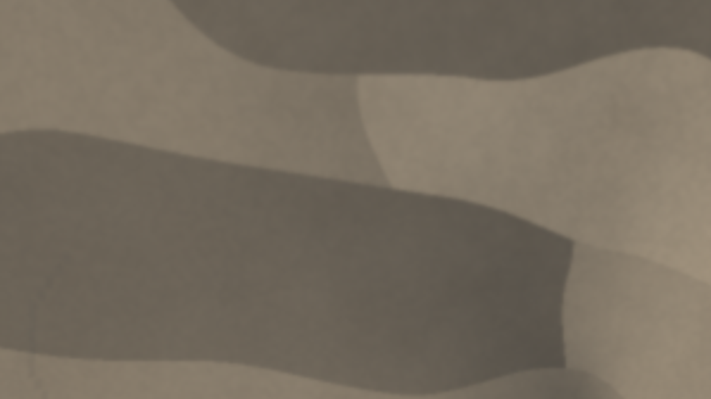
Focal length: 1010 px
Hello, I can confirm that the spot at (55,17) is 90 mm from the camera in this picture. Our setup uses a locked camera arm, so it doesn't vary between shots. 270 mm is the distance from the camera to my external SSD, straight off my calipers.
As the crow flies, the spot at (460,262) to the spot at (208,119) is 29 mm.
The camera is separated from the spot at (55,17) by 90 mm.
